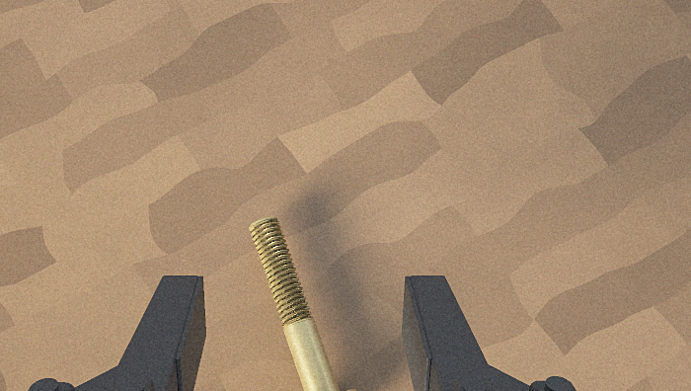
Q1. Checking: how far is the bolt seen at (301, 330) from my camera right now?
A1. 20.8 centimeters.

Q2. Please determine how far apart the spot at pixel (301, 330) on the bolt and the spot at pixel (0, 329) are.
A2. 9.5 centimeters.

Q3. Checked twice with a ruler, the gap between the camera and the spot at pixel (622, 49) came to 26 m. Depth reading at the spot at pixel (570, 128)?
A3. 24.9 centimeters.

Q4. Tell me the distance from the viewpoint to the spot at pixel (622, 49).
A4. About 26 centimeters, going by the photo. Is 26 m a typo?

